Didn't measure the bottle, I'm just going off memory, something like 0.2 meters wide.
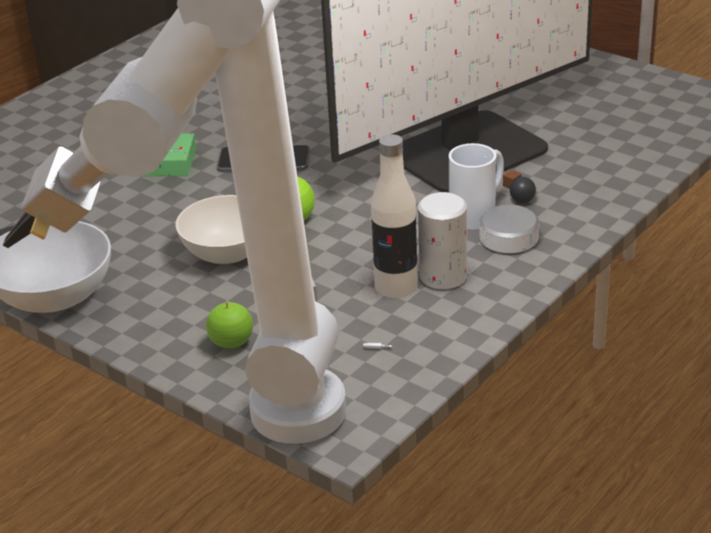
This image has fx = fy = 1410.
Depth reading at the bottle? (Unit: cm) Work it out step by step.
Real span ~ 5.9 cm
Edge pixels: (371, 217), (415, 215)
Span in the image = sqrt((415 - 371)**2 + (217 - 215)**2) = 44 px
Depth = focal length * real span / span in the image = 1410 * 5.9 / 44 = 189.1 cm
